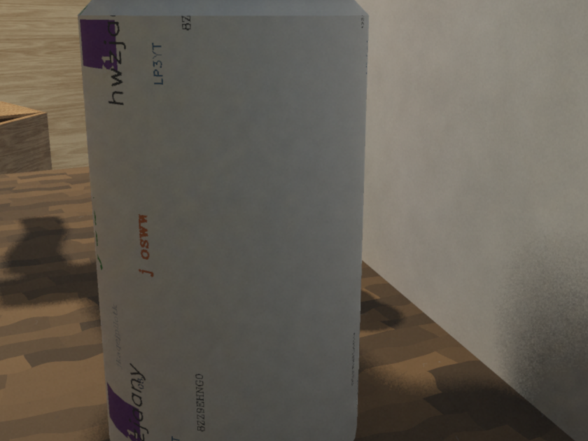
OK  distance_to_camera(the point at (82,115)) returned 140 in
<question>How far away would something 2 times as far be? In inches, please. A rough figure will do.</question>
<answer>280 in.</answer>
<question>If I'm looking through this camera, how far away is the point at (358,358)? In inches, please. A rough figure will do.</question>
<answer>~8 in.</answer>
